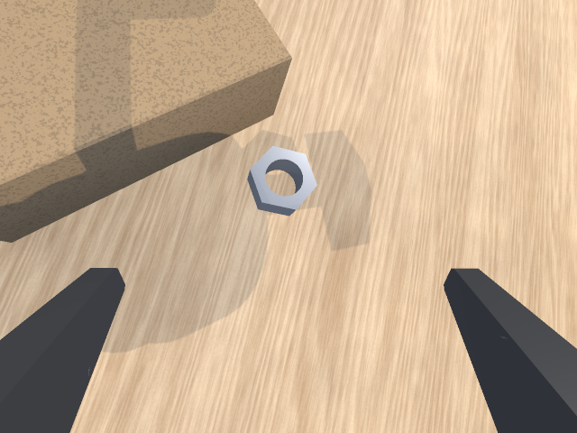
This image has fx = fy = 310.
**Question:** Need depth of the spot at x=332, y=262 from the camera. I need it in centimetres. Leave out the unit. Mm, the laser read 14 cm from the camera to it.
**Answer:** 14

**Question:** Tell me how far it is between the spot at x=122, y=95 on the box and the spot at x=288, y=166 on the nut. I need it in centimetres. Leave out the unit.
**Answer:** 7

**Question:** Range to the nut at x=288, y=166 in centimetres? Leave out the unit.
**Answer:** 14

